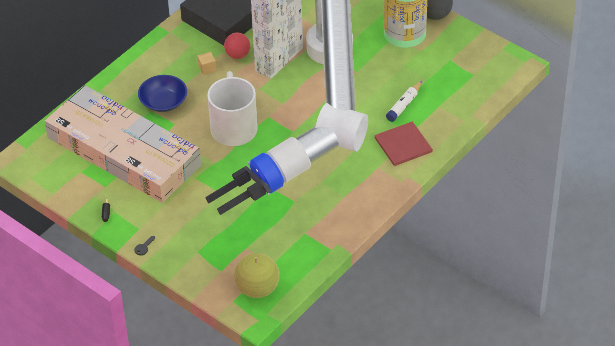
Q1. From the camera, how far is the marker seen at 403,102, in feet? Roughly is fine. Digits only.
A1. 10

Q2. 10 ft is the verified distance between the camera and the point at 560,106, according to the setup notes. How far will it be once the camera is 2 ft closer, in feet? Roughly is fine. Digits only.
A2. 8

